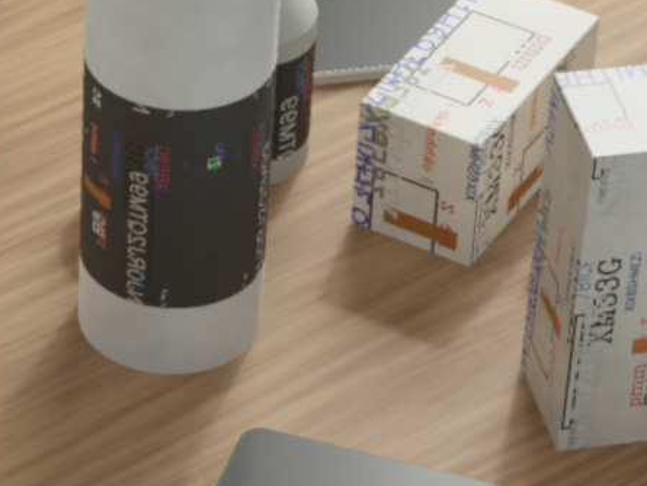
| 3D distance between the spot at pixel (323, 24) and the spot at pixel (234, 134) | 0.3 metres. |
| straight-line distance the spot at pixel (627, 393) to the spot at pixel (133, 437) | 0.23 metres. |
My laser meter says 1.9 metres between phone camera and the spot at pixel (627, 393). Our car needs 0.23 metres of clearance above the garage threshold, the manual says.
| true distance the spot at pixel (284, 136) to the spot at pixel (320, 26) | 0.13 metres. |
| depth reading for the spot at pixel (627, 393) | 1.9 metres. |
